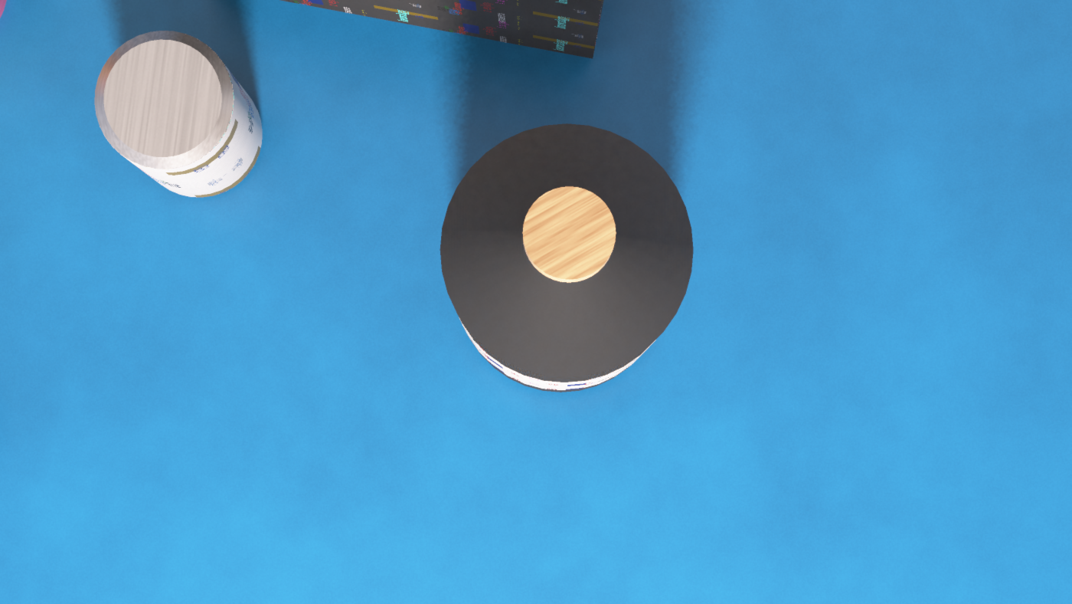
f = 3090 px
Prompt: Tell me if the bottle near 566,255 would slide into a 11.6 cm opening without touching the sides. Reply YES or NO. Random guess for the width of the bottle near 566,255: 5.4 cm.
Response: YES.

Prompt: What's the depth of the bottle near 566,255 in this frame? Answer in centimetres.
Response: Around 99.5 cm.

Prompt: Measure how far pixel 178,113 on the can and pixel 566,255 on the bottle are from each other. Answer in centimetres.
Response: Around 23.8 cm.

